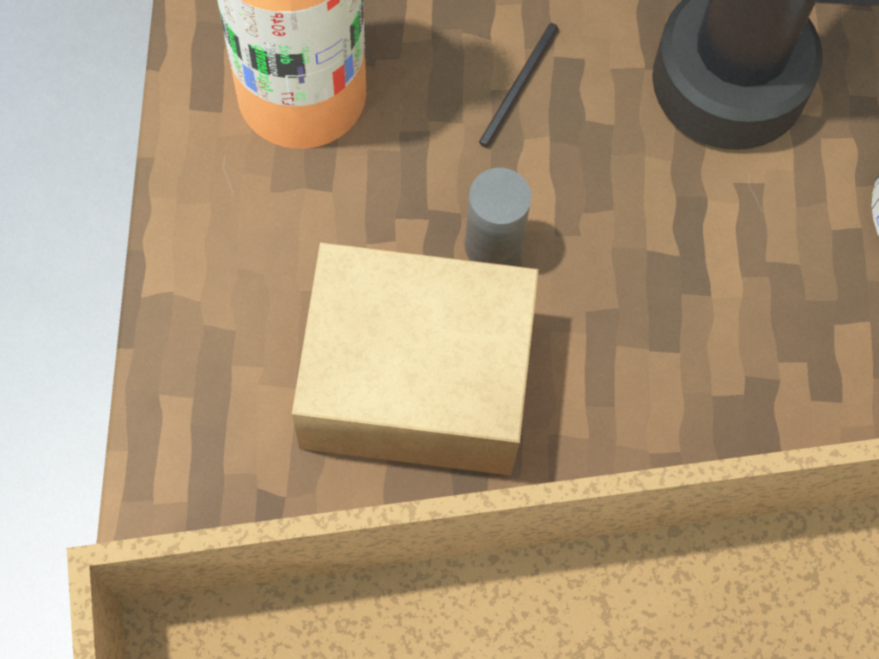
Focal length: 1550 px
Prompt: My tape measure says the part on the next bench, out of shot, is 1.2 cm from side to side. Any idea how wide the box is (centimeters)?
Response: 9 cm

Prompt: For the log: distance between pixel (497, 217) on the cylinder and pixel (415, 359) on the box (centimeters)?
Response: 7.1 cm

